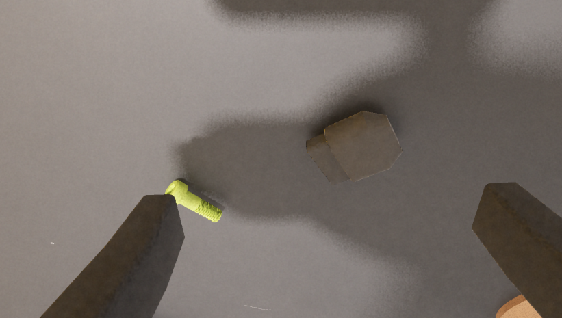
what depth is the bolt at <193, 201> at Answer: The bolt at <193, 201> sits 132 mm from the camera.
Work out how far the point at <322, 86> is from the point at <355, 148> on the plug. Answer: From the point at <355, 148> on the plug to the point at <322, 86> it is 22 mm.
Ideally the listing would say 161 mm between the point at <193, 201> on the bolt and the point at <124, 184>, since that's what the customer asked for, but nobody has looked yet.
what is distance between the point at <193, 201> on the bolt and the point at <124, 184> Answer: The vector from the point at <193, 201> on the bolt to the point at <124, 184> has a length of 29 mm.
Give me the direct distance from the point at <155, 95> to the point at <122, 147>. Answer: Straight-line distance, the point at <155, 95> to the point at <122, 147>: 28 mm.
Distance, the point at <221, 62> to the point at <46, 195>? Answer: Straight-line distance, the point at <221, 62> to the point at <46, 195>: 99 mm.
